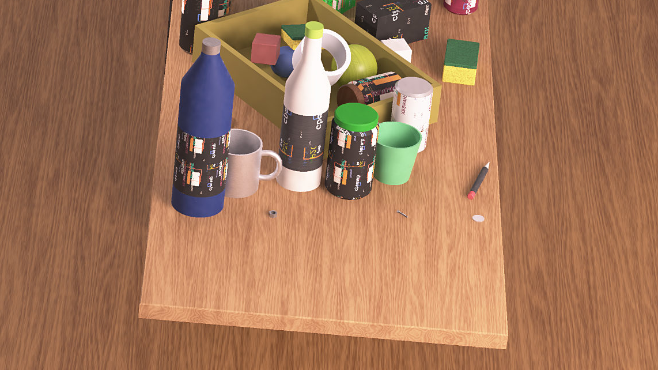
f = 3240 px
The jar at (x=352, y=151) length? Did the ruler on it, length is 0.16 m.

0.16 m.

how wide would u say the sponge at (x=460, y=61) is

Roughly 0.06 m.

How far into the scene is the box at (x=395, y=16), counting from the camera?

Roughly 5.74 m.

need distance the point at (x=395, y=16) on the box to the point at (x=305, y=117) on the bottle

Roughly 0.53 m.

